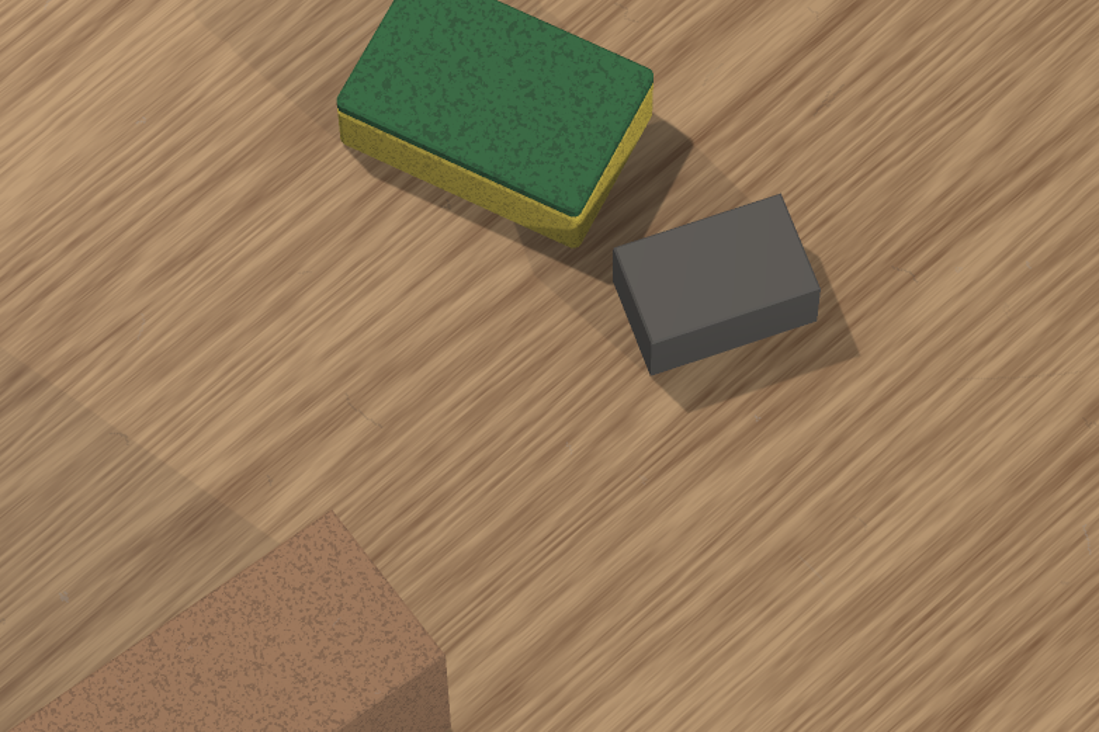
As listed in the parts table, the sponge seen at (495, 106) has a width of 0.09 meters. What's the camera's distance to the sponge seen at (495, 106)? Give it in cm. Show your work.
True size ≈ 9.0 cm (from the question)
Endpoints: (454, 194), (535, 16)
Apparent size = sqrt((535 - 454)^2 + (194 - 16)^2) = 196 px
Focal length ≈ 4640 px
Depth = focal length * true size / apparent size = 4640 * 9.0 / 196 = 213.1 cm
